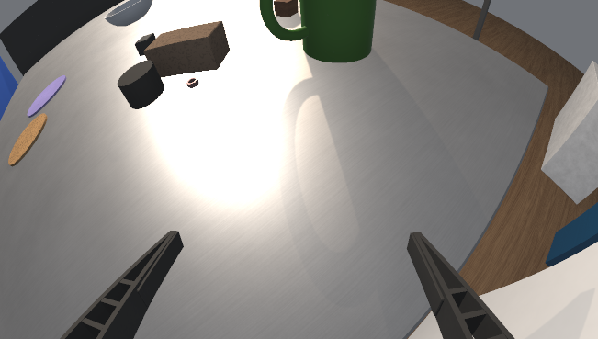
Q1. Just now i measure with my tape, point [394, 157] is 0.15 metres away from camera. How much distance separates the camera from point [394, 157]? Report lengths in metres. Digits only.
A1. 0.15

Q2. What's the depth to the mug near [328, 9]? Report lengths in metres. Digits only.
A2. 0.175

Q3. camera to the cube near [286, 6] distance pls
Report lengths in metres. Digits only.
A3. 0.278

